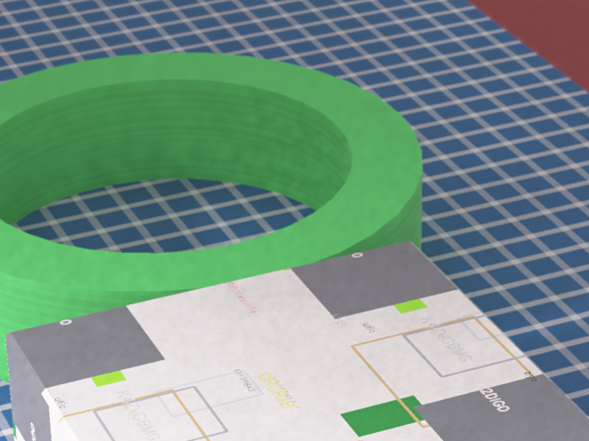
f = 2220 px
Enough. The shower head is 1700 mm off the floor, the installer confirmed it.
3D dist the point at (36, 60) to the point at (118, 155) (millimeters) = 71
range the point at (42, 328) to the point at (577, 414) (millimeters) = 92
